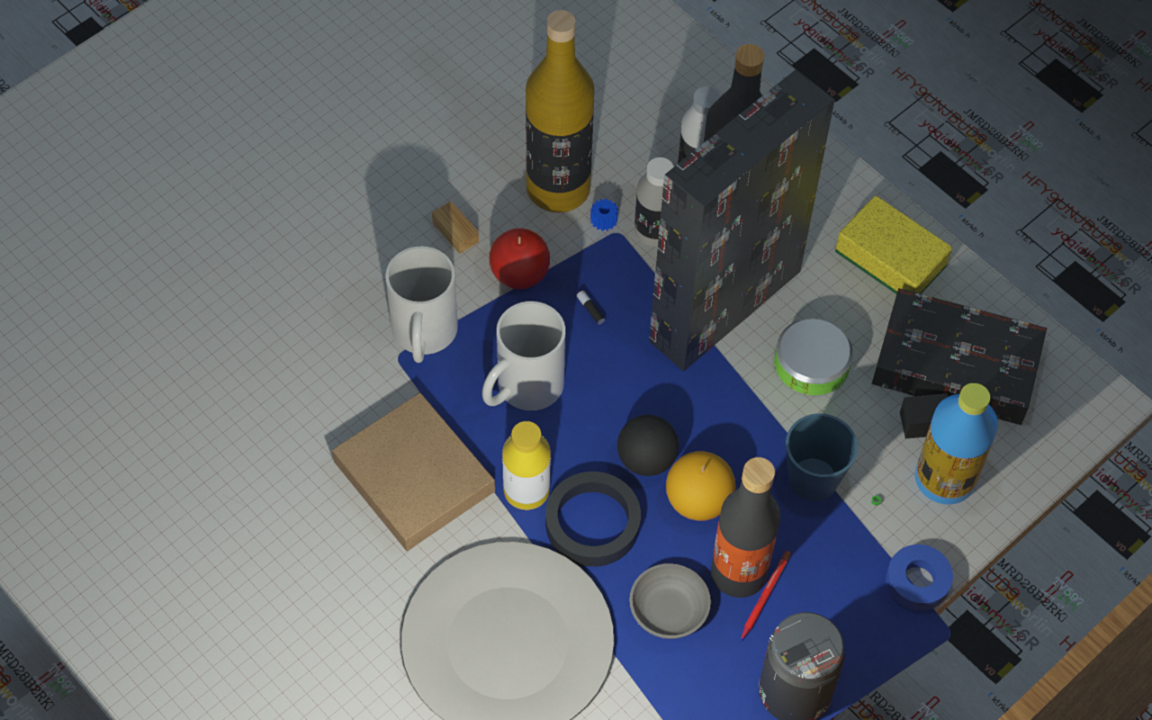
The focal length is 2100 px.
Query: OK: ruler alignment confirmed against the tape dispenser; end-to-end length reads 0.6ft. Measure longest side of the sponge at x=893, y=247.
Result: 0.4ft
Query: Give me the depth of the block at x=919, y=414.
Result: 7.5ft
